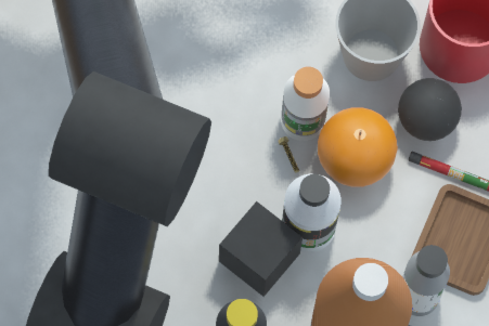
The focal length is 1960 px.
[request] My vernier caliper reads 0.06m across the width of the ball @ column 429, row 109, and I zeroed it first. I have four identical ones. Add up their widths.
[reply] 0.24m
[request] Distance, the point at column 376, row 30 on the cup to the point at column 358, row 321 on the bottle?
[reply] 0.44m
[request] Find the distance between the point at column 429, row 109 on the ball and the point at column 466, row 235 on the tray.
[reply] 0.13m
